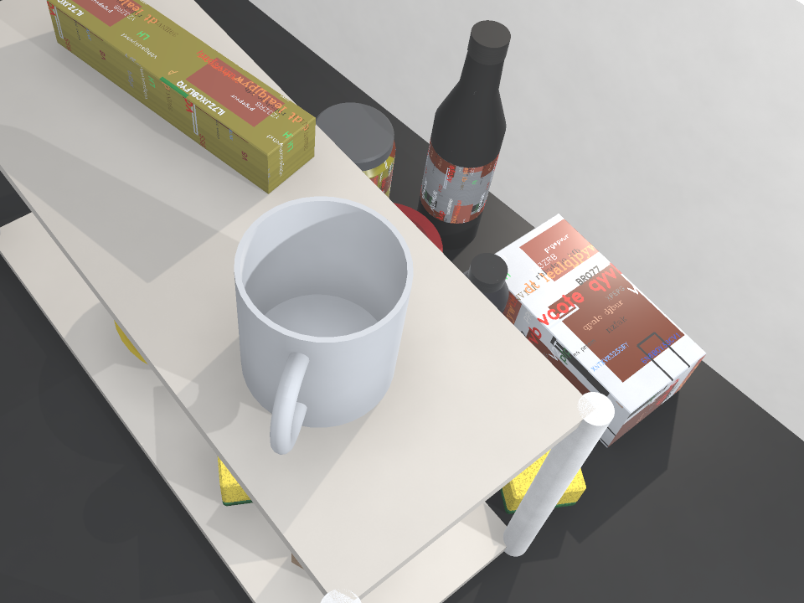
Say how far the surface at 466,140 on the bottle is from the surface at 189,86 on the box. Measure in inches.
It's about 10 inches.
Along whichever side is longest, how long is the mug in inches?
I'd put the mug at 5 inches.
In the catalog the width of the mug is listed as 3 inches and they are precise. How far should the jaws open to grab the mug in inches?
3 inches
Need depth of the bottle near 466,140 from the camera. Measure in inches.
That's 27 inches.
